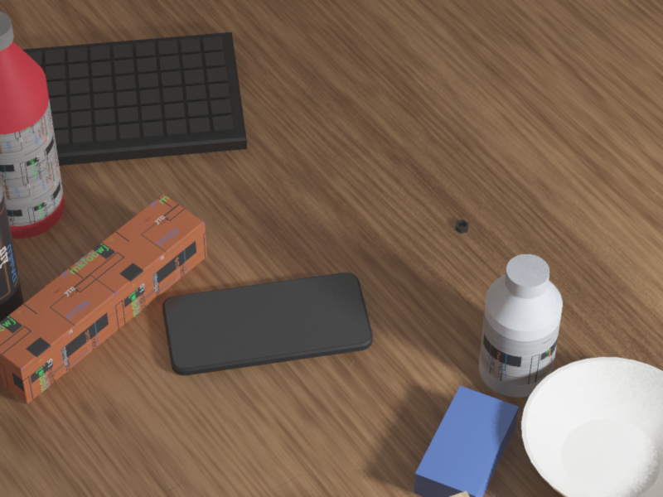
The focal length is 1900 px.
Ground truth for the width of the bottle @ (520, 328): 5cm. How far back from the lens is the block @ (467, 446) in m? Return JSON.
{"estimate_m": 1.26}
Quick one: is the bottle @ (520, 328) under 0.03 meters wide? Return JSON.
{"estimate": false}
